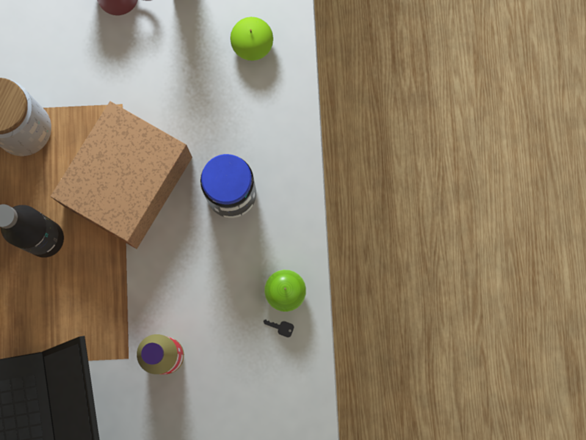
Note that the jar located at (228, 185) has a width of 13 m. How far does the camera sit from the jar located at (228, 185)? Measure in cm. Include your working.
13 m can't be right, so I'll go by the picture.
True span ≈ 7.6 cm
Endpoints: (204, 194), (253, 177)
Span in pixels = sqrt((253 - 204)^2 + (194 - 177)^2) = 52 px
Focal length ≈ 1020 px
Depth = focal length * true span / span in pixels = 1020 * 7.6 / 52 = 149.1 cm
